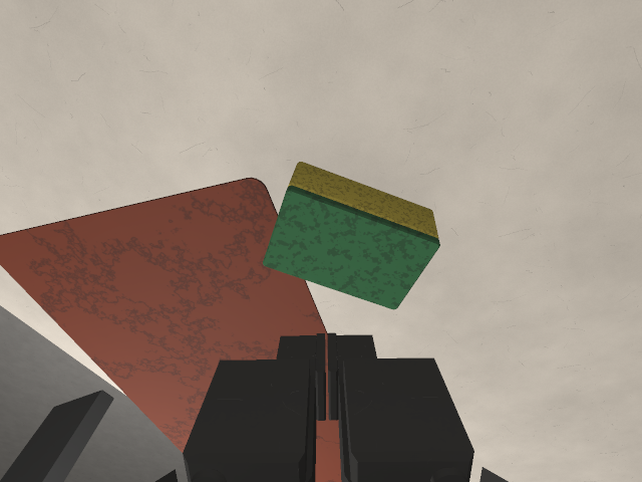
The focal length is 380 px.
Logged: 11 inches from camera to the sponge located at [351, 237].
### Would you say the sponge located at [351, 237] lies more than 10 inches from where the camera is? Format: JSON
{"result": true}

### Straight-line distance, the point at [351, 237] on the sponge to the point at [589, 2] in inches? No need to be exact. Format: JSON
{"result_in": 8}

